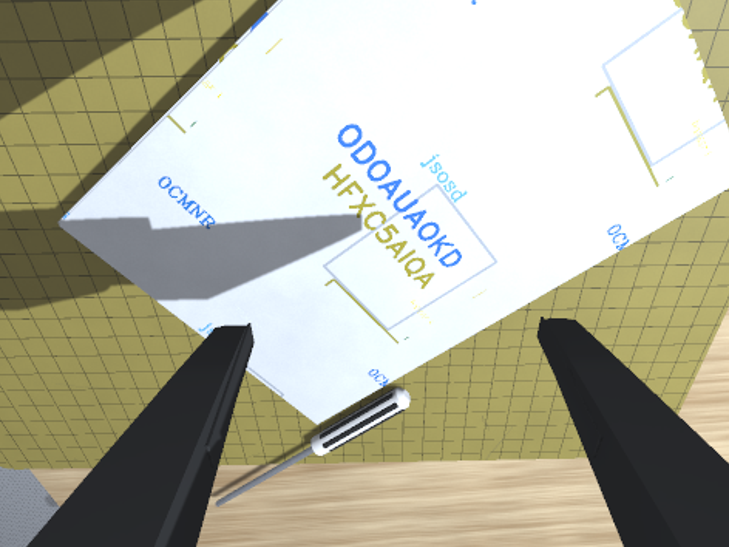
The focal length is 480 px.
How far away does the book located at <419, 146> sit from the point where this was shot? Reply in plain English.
I'd say 169 millimeters.

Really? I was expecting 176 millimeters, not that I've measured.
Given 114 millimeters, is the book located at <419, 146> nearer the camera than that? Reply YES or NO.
NO

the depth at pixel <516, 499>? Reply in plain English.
Roughly 308 millimeters.

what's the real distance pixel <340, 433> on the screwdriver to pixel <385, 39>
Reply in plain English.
Around 193 millimeters.

